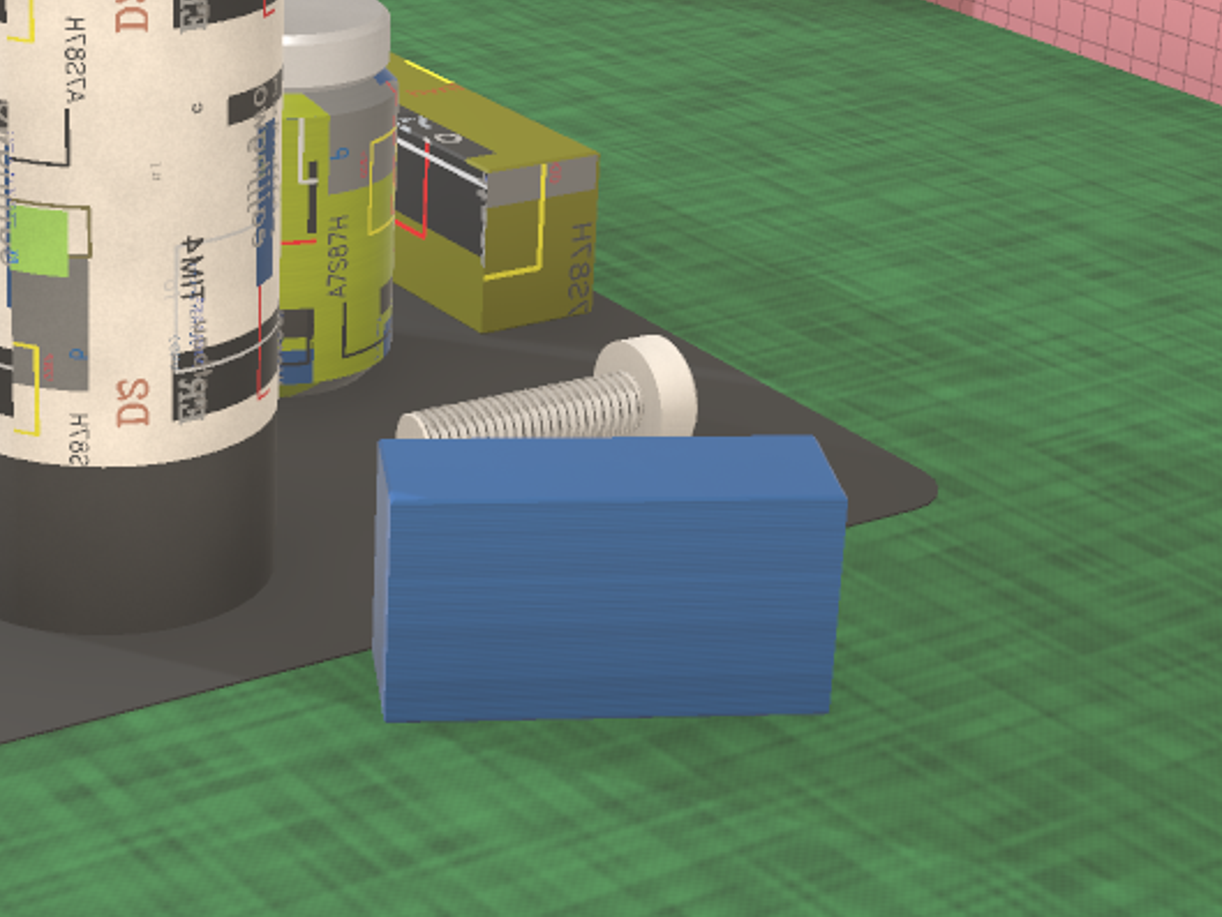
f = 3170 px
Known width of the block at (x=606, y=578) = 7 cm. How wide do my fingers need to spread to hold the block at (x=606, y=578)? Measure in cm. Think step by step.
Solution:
Real span = 7.0 cm (given)
So the width is 7.0 cm.
